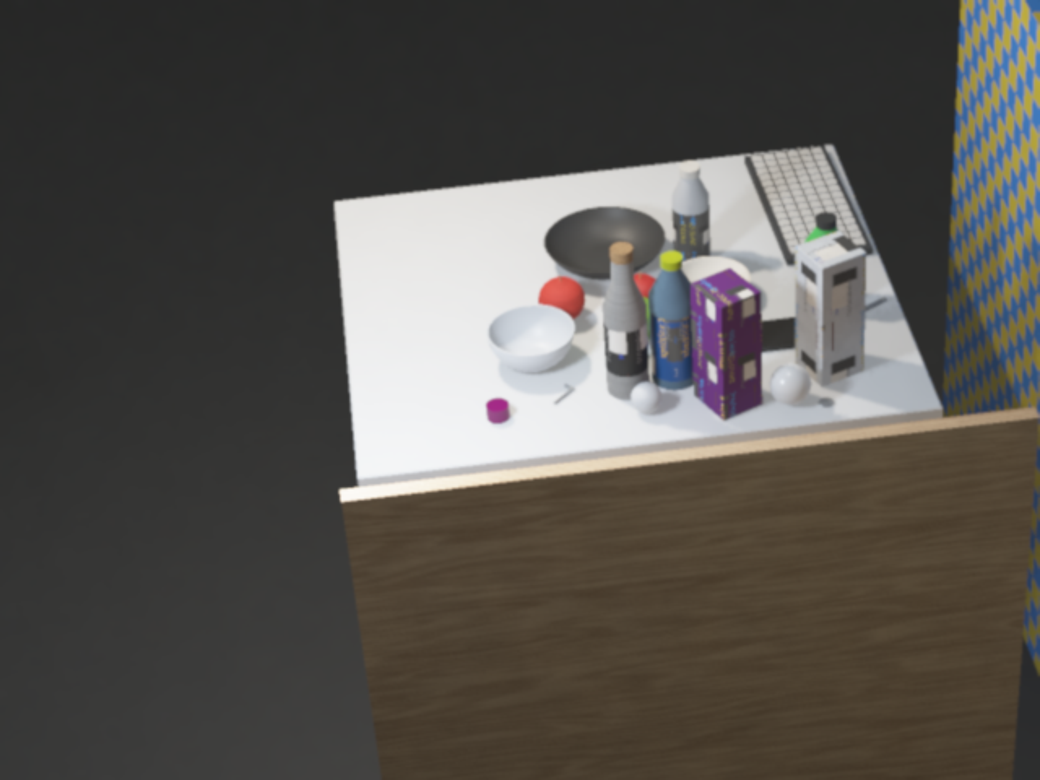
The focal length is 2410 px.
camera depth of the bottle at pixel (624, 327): 3.25 m
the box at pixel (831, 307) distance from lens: 3.25 m
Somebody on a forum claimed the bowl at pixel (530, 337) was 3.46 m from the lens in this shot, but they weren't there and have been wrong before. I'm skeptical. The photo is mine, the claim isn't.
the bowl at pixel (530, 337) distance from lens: 3.44 m
